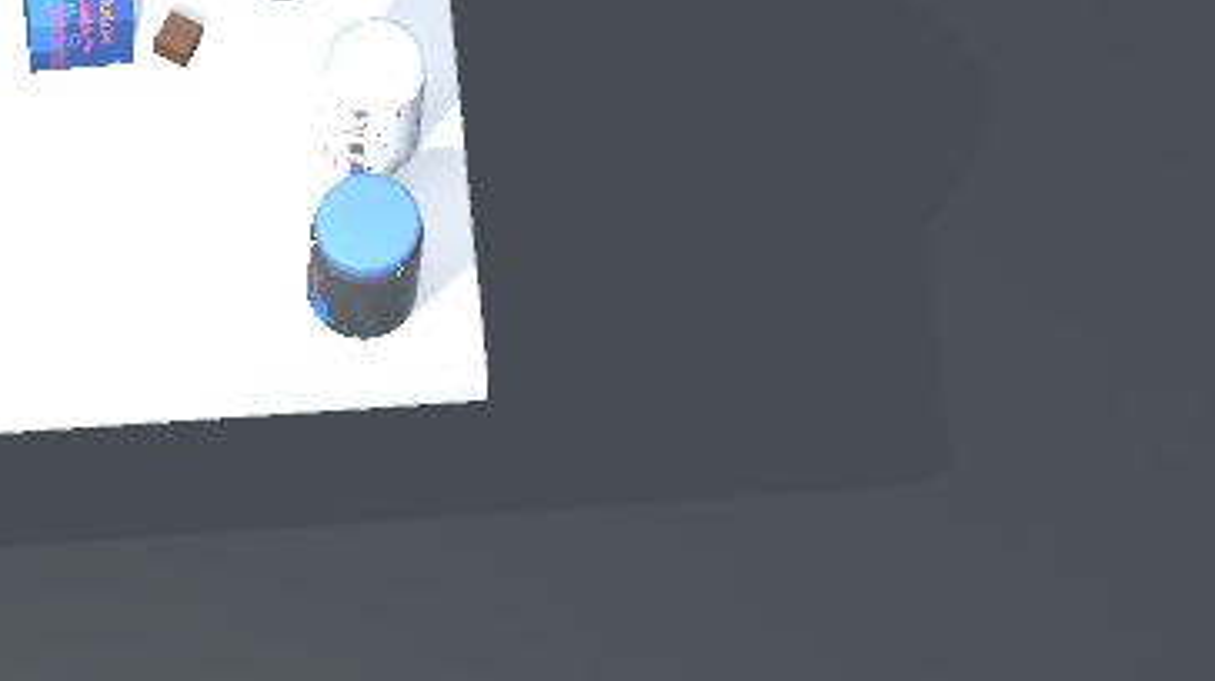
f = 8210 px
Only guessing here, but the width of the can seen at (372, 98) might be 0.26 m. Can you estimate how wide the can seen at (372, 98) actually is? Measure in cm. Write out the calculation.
Distance from the camera ~ 525.8 cm
Edge pixels: (321, 92), (421, 102)
Size in the image = sqrt((421 - 321)**2 + (102 - 92)**2) = 100 px
Physical size = distance from the camera * size in the image / focal length = 525.8 * 100 / 8210 = 6.4 cm
